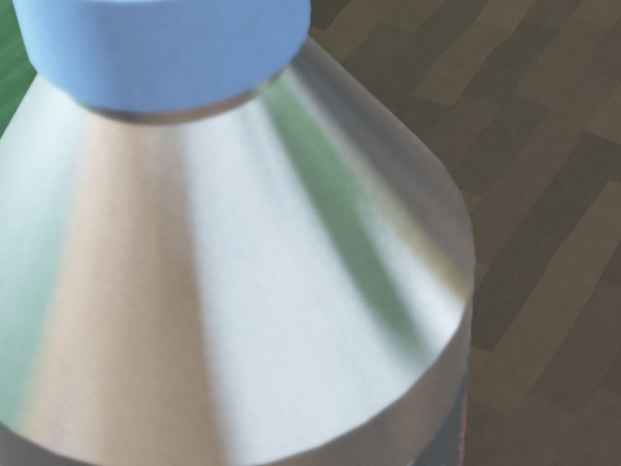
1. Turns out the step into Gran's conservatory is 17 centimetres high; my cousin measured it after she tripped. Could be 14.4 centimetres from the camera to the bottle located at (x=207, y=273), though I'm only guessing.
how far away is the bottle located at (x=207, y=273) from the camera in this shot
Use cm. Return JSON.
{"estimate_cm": 12.9}
